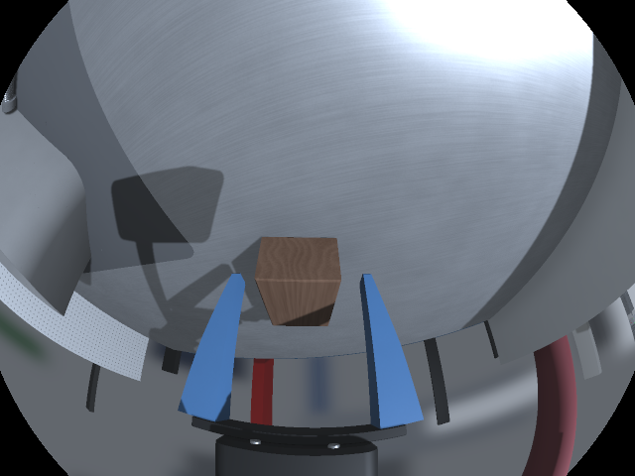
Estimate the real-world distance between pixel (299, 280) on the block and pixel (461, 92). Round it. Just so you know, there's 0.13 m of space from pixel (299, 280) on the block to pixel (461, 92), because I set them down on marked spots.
0.13 m
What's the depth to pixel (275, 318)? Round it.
0.16 m
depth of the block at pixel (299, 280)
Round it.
0.12 m
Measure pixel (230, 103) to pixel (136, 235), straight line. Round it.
0.14 m
